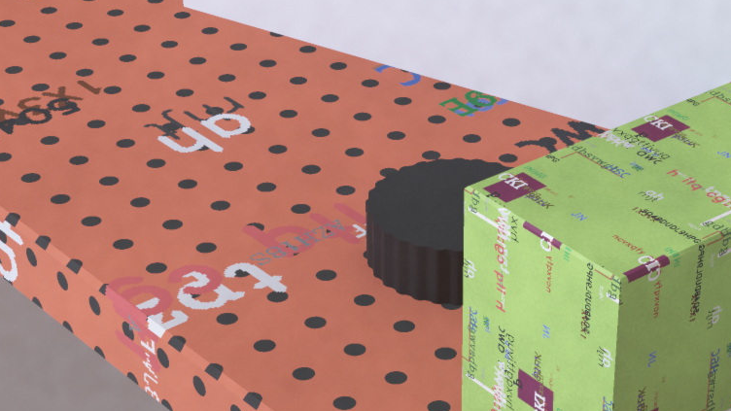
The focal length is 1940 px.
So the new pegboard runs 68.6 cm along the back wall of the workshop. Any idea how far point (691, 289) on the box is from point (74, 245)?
23.3 cm
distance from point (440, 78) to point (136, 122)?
11.5 cm
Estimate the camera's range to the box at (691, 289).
47.6 cm
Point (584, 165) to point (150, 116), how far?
24.4 cm
